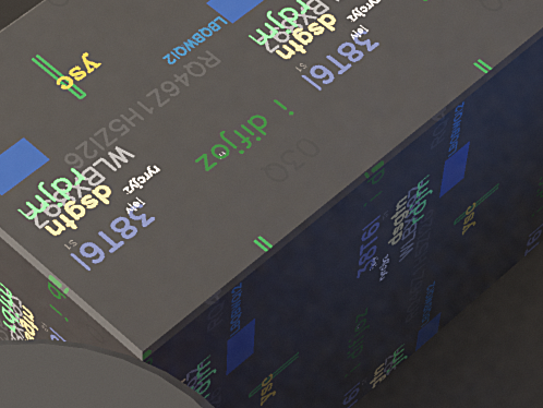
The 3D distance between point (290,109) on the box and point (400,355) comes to 0.07 m.
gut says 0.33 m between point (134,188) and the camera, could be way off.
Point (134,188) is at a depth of 0.35 m.
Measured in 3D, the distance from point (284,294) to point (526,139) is 0.06 m.
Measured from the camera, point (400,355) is 0.41 m away.
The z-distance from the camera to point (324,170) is 0.35 m.
